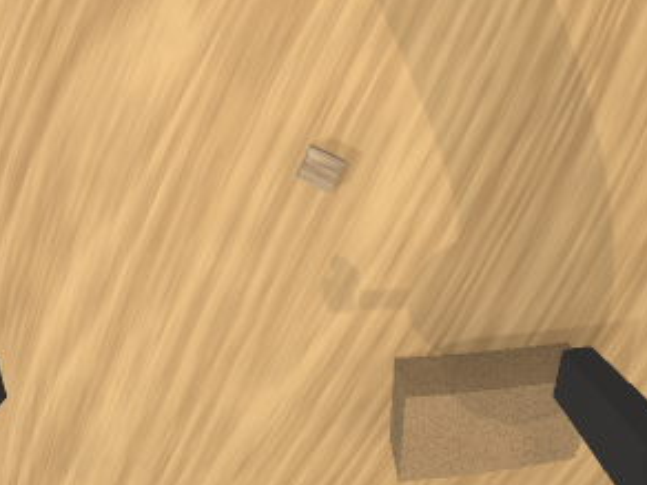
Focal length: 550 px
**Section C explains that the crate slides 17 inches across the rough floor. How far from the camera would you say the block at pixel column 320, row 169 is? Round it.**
13 inches

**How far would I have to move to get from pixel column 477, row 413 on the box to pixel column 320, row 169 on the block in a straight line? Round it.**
7 inches

